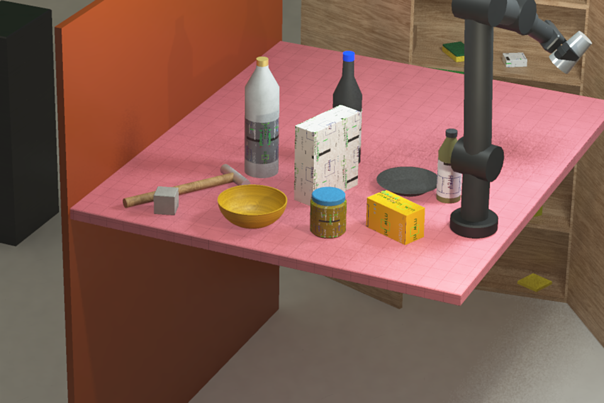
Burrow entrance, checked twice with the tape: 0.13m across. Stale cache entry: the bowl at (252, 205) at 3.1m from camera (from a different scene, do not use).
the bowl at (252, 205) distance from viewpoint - 5.5m.
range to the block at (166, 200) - 5.46m.
